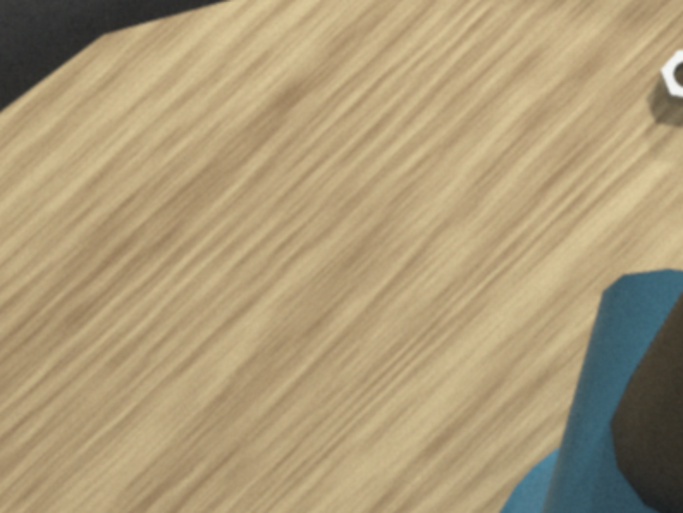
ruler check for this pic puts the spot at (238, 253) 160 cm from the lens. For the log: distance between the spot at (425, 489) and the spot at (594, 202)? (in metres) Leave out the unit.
0.157
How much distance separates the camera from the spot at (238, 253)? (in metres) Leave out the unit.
1.6
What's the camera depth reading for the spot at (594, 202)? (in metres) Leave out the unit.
1.614
